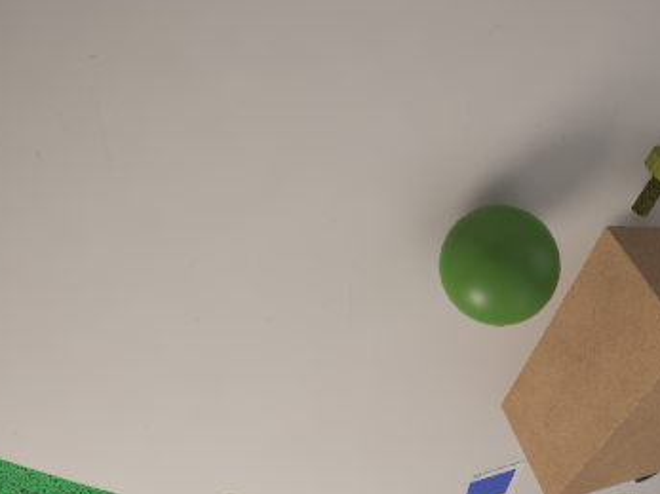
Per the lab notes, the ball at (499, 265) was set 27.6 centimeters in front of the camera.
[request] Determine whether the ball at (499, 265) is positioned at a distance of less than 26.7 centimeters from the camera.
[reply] No.
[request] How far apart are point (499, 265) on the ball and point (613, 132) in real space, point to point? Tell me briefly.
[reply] 9.9 centimeters
